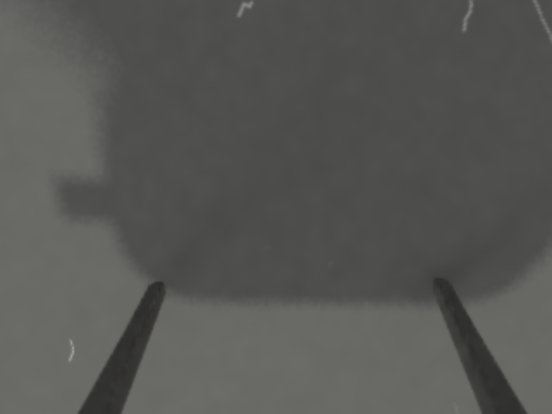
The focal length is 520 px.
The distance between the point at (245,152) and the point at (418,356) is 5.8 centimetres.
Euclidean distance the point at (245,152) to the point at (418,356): 5.8 centimetres
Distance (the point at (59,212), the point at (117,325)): 2.8 centimetres
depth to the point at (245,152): 9.4 centimetres
